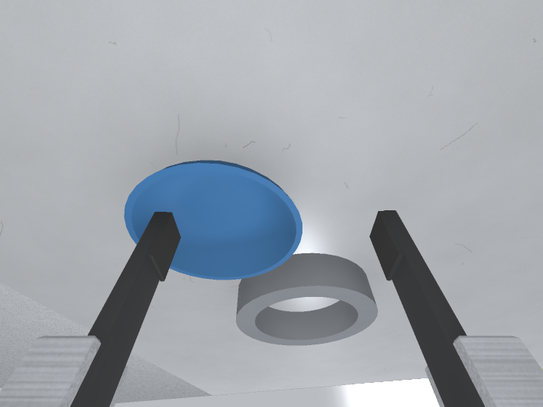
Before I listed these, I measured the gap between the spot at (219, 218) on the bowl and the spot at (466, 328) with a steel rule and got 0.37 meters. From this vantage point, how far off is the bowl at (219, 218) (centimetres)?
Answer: 17.4 cm
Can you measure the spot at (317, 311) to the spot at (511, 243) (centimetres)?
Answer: 18.8 cm
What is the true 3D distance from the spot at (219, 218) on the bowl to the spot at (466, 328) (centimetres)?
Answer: 37 cm
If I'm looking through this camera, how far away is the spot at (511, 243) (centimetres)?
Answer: 21 cm
